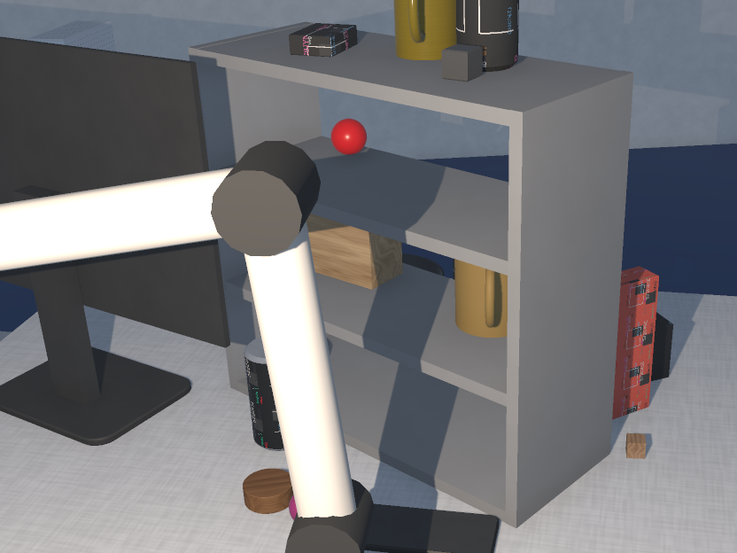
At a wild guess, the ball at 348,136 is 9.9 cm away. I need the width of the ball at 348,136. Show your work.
Depth: about 123.0 cm
Edges: (331, 136), (366, 136)
Span in the image = 366 - 331 = 35 px
Focal length: about 1050 px
Real span = depth * span in the image / focal length = 123.0 * 35 / 1050 = 4.1 cm
